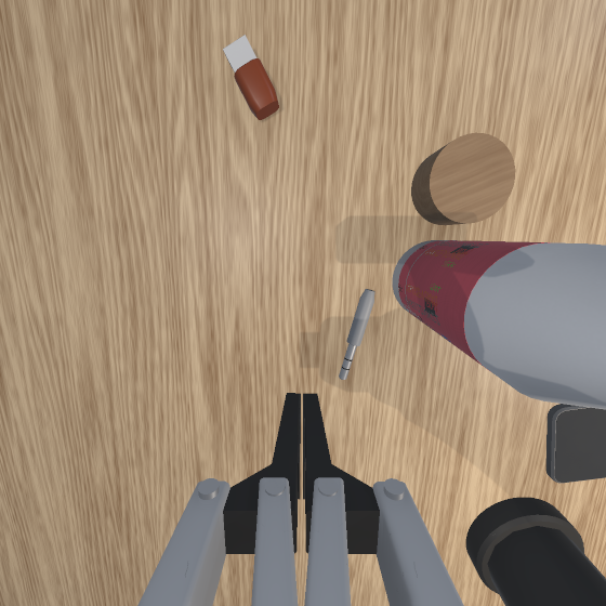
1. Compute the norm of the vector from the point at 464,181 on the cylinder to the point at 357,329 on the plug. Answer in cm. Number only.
11.4
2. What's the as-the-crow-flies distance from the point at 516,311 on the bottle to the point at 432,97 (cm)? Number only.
16.8
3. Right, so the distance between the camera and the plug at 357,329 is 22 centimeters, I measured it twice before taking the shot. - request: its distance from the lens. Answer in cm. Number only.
22
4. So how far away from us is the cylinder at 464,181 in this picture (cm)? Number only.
17.8
